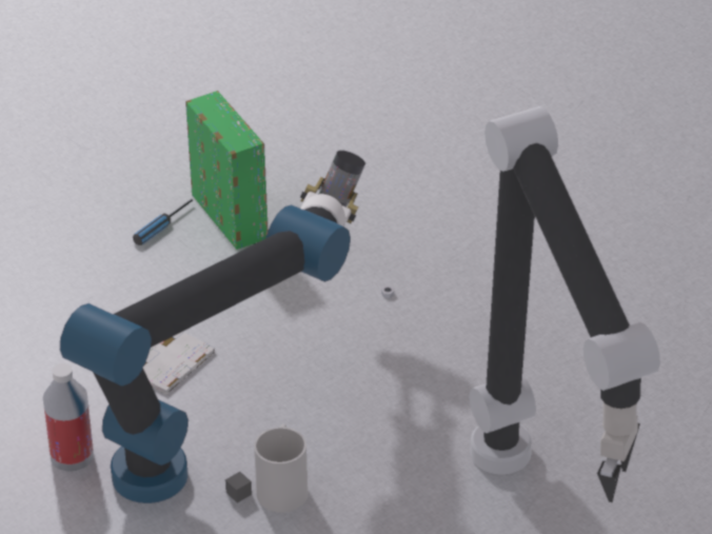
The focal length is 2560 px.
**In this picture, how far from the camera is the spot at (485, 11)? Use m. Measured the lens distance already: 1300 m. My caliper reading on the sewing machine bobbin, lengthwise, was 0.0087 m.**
1300 m can't be right. It looks like about 4.9 m.

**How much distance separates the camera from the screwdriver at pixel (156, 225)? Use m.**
4.3 m

